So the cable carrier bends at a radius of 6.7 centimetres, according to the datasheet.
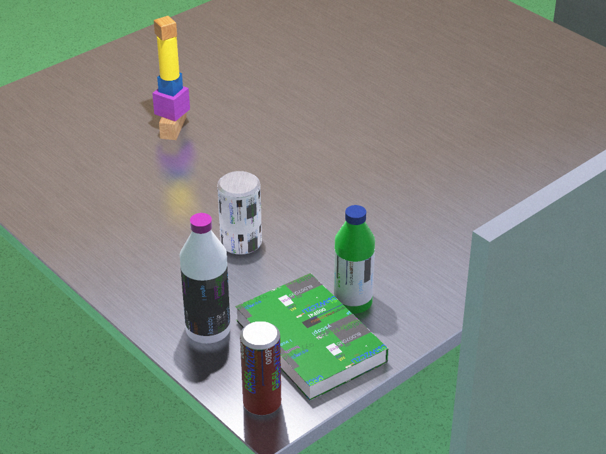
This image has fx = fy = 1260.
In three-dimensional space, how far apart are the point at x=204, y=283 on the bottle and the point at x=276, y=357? Around 17 centimetres, point to point.
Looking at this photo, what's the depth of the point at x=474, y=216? It's roughly 207 centimetres from the lens.
